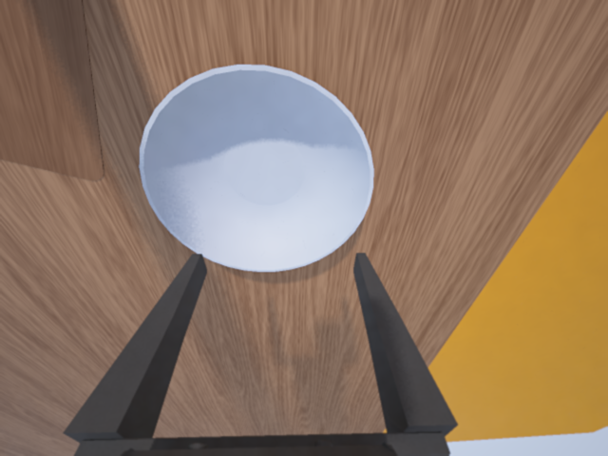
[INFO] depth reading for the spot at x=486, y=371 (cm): 212.1
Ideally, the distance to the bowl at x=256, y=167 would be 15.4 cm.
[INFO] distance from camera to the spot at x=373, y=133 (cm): 24.3
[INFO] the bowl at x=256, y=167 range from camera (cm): 25.3
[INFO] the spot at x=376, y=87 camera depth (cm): 21.9
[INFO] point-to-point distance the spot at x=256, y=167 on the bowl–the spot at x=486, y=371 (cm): 271
